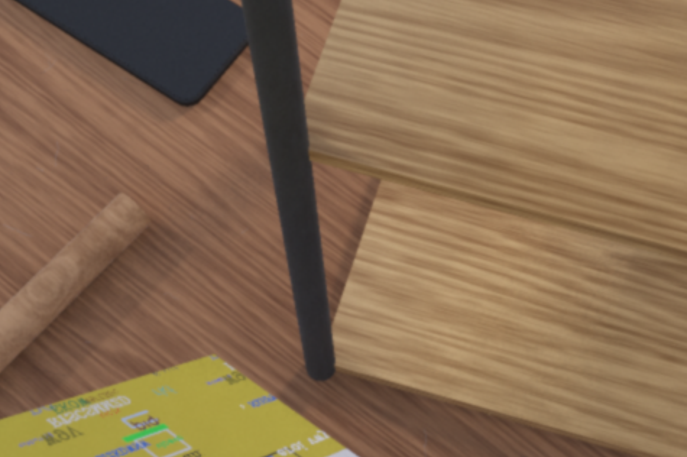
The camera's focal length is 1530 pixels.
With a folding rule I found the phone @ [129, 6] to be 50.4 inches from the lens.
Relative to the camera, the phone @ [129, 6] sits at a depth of 50.4 inches.
